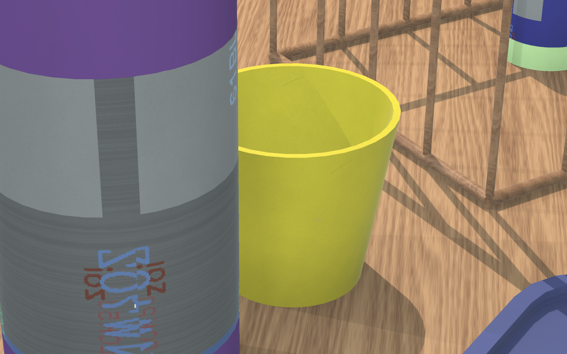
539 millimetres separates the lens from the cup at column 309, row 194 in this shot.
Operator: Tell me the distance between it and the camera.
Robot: The distance from the camera to the cup at column 309, row 194 is 539 millimetres.
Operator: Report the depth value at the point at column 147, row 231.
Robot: The point at column 147, row 231 is at a depth of 439 millimetres.
